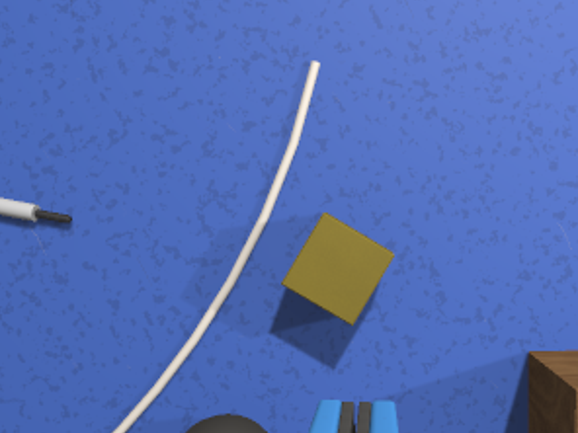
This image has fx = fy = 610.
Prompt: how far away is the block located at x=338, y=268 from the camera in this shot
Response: approximately 229 mm

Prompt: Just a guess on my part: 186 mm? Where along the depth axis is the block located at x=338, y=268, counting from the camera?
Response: approximately 229 mm

